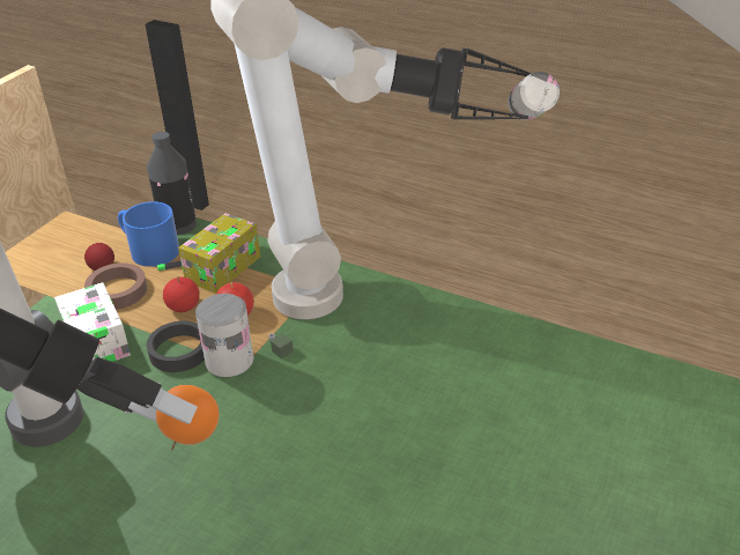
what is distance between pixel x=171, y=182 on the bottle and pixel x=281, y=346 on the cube 419 mm
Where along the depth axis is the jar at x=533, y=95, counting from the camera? 1356 mm
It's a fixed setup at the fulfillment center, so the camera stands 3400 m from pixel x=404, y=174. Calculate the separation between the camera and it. About 3402 mm, going by the photo. Is 3400 m a typo?
